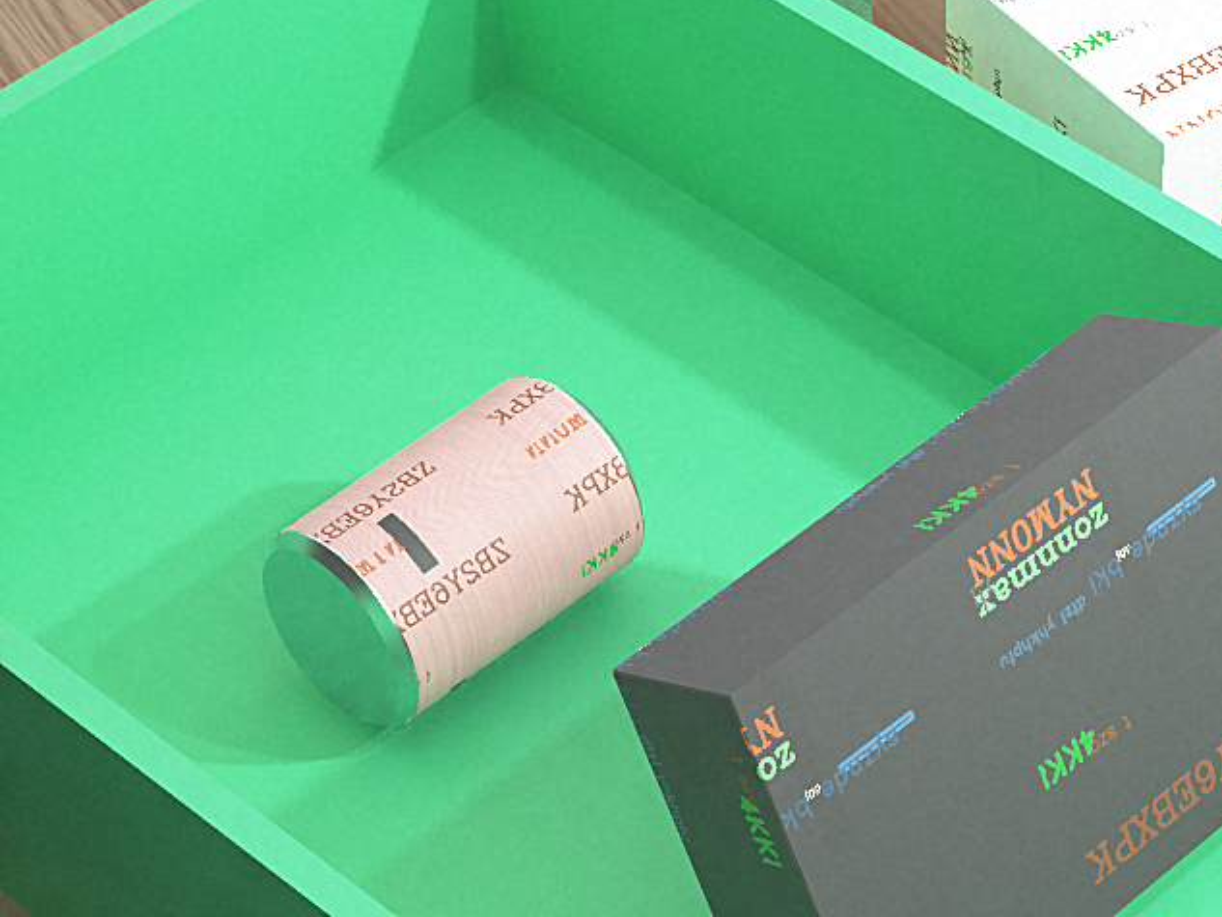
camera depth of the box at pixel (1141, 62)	1.8m
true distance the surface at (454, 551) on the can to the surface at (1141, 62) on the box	0.3m
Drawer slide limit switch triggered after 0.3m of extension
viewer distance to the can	1.6m
